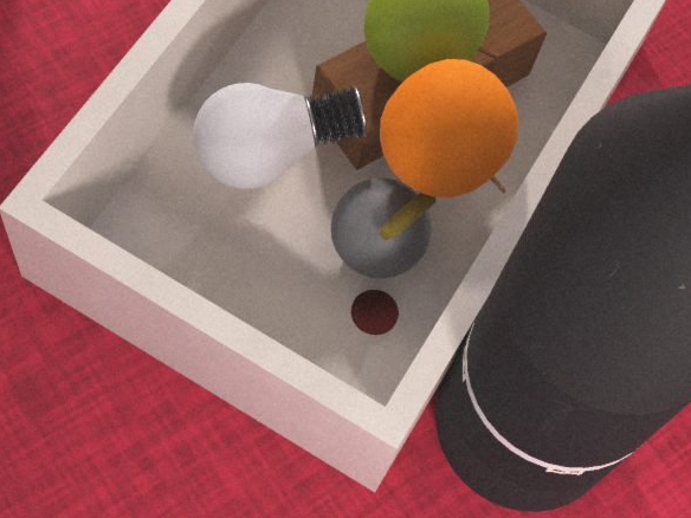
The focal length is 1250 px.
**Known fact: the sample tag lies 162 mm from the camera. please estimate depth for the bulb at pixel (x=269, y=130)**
576 mm

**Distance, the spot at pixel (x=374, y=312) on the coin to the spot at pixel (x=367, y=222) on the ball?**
52 mm

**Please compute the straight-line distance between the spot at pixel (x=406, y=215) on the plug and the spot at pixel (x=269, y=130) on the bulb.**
74 mm

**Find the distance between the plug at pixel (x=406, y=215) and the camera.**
579 mm

